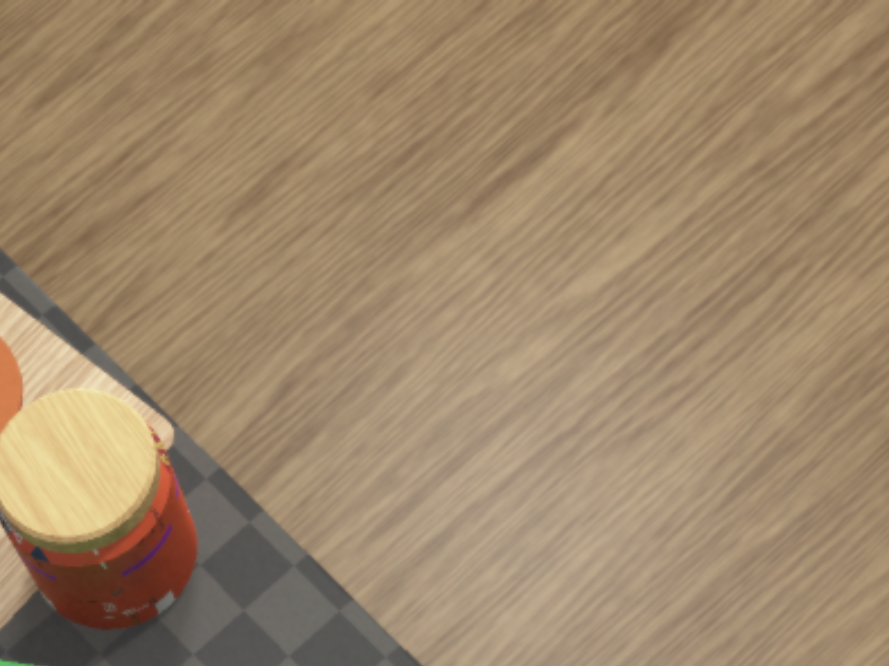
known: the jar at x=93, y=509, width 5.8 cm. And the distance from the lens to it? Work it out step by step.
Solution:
True size: about 5.8 cm (as stated)
Edges: (19, 551), (170, 465)
Apparent size = sqrt((170 - 19)^2 + (551 - 465)^2) = 174 px
Focal length: about 2260 px
Depth = focal length * true size / apparent size = 2260 * 5.8 / 174 = 75.3 cm
